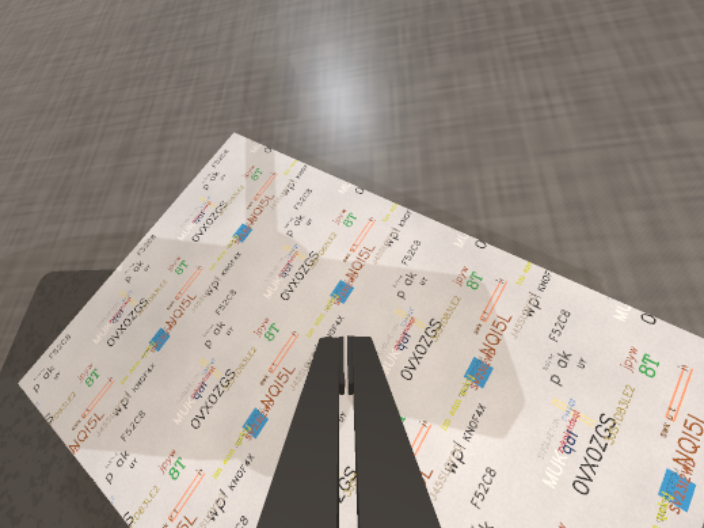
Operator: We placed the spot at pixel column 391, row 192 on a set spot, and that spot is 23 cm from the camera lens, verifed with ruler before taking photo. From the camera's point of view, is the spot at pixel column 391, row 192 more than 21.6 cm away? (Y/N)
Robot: Y
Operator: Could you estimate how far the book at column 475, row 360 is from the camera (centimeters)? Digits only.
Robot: 13.8
